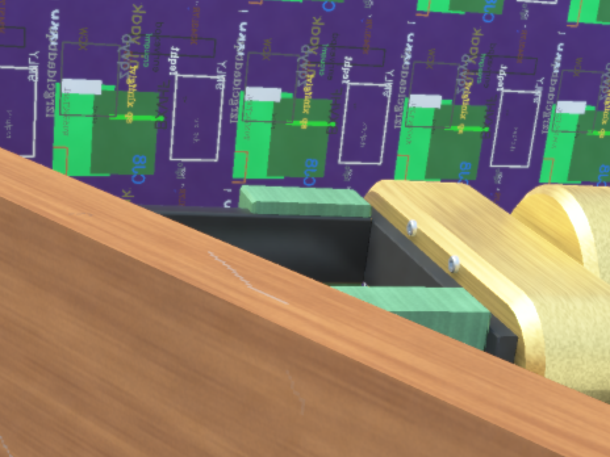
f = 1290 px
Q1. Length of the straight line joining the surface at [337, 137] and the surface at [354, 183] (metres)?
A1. Looks like 0.025 m.

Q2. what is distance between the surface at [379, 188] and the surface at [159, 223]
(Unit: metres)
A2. Just about 0.198 m.

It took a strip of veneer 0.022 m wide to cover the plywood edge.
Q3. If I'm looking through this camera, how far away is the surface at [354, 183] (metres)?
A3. 0.618 m or so.

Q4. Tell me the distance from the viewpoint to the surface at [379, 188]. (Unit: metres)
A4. It's about 0.431 m away.

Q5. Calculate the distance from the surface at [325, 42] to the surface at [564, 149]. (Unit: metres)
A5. About 0.144 m, straight-line.

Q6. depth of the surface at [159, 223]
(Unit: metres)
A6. 0.24 m, roughly.

